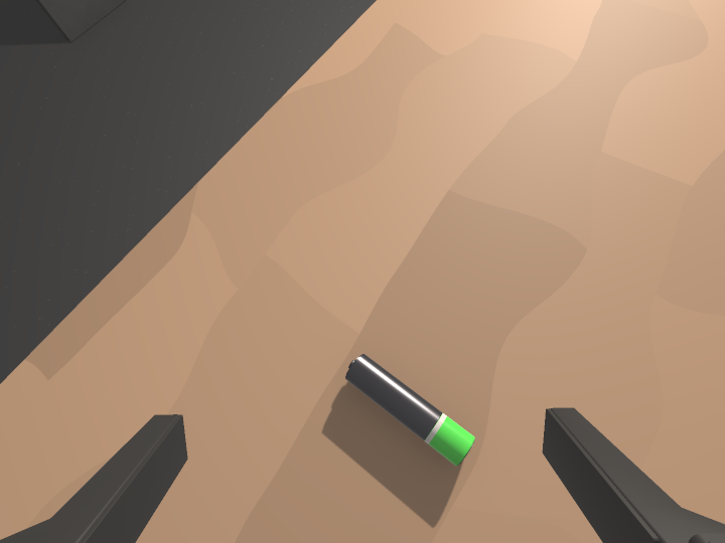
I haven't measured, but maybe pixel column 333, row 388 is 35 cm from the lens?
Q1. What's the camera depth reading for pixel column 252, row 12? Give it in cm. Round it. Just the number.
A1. 160

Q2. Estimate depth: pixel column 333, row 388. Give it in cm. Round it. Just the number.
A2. 14

